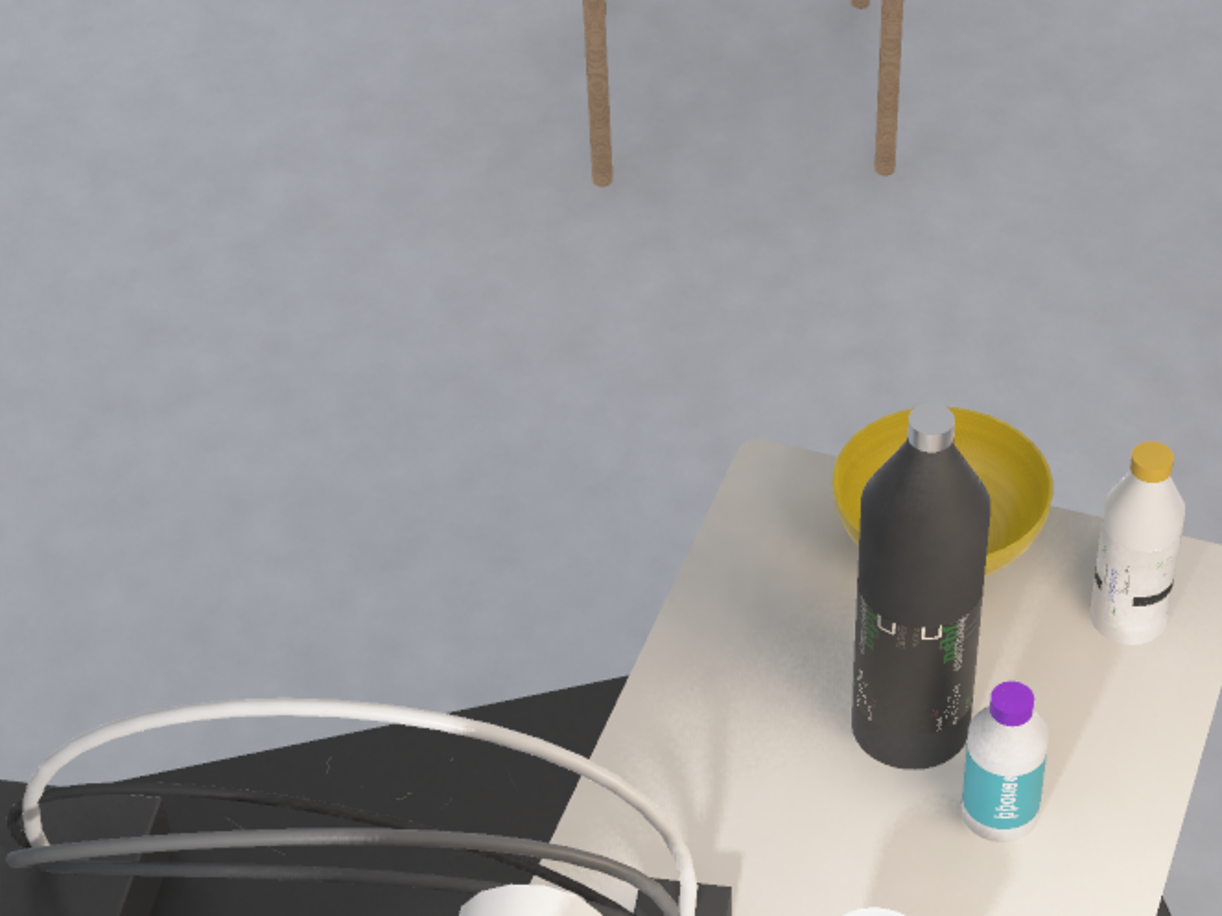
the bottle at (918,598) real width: 0.09 meters
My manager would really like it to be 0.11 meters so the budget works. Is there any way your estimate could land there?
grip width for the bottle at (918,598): 0.09 meters
